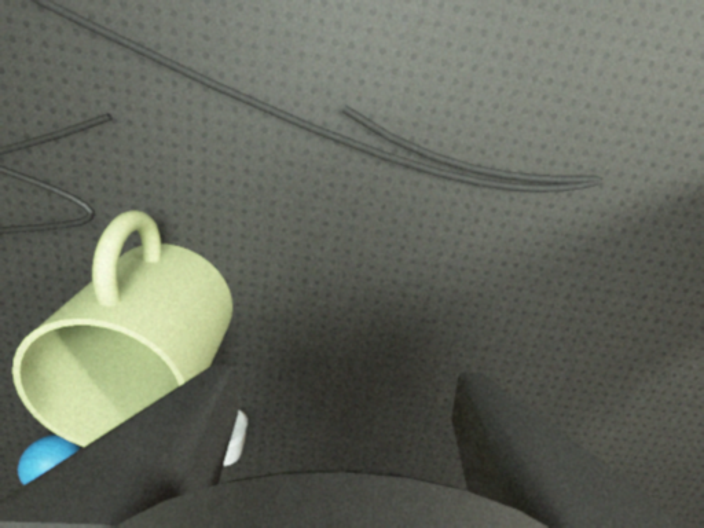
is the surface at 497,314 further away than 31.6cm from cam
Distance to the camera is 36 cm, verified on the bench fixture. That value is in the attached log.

Yes.

